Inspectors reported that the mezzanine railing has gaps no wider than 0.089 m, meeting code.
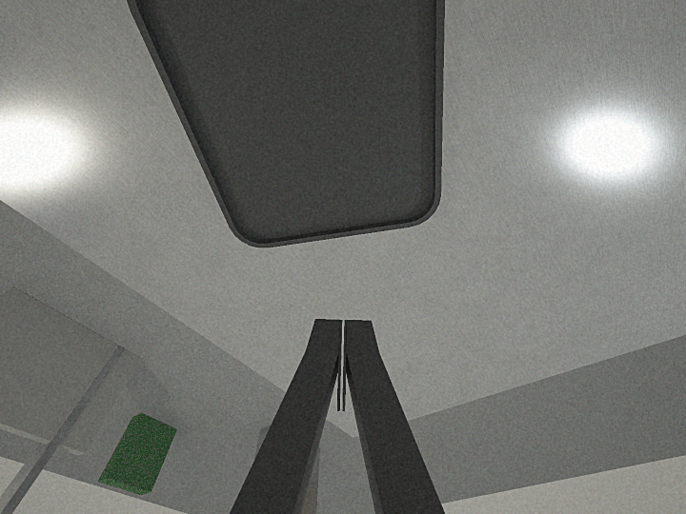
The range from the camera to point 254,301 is 0.42 m.
